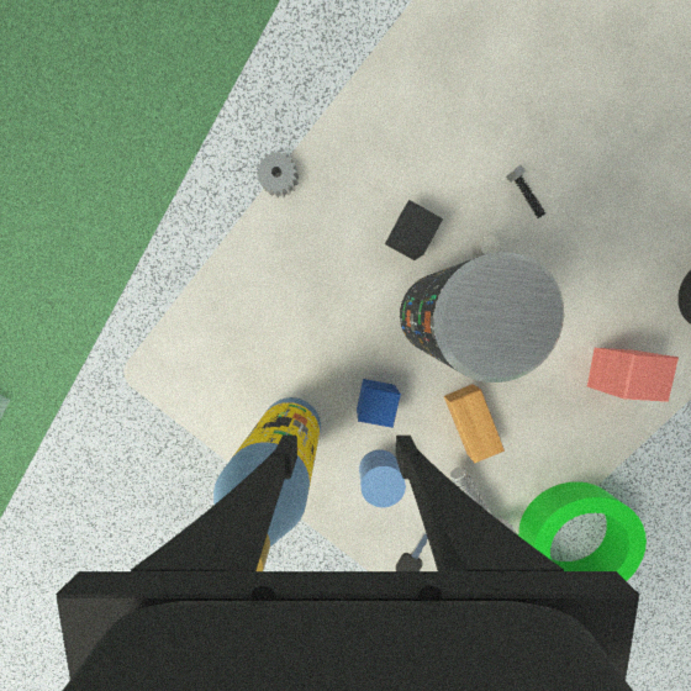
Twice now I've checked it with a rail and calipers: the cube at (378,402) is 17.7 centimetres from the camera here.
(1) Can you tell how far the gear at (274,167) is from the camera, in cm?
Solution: 17.2 centimetres
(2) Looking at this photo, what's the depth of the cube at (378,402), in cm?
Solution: 17.7 centimetres
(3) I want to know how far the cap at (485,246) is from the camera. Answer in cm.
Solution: 17.5 centimetres
